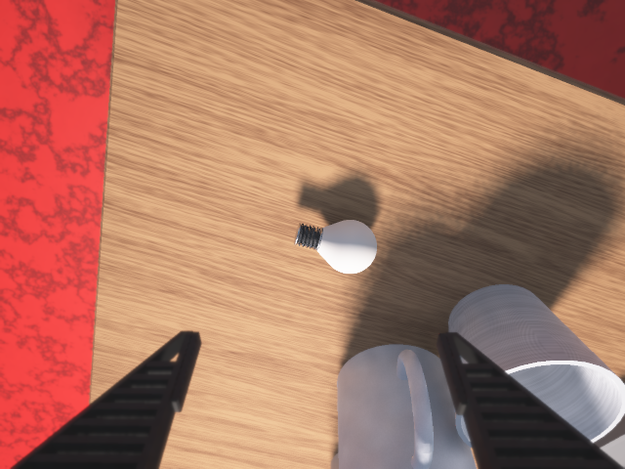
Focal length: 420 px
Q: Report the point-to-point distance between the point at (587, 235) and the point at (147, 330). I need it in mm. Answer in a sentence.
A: Going straight from the point at (587, 235) to the point at (147, 330) covers 305 mm.
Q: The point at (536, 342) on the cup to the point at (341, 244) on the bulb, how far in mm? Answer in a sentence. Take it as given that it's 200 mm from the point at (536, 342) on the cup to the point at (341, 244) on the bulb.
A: A straight line from the point at (536, 342) on the cup to the point at (341, 244) on the bulb would be 200 mm long.
